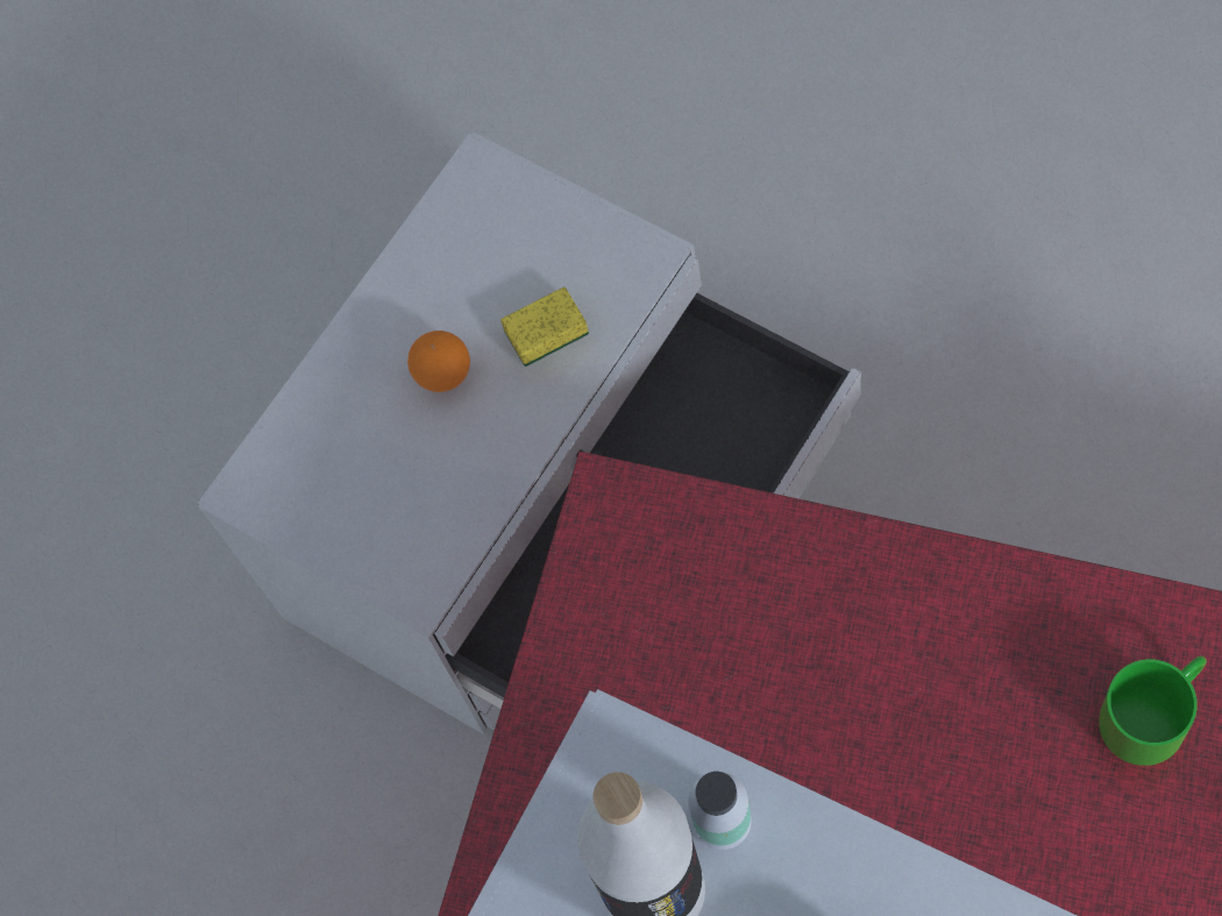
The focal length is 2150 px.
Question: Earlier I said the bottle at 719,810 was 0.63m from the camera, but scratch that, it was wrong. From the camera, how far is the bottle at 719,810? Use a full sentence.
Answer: The bottle at 719,810 has a depth from the camera of 1.56m.

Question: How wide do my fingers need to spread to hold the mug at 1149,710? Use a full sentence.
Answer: For the mug at 1149,710, the width is 0.09m.

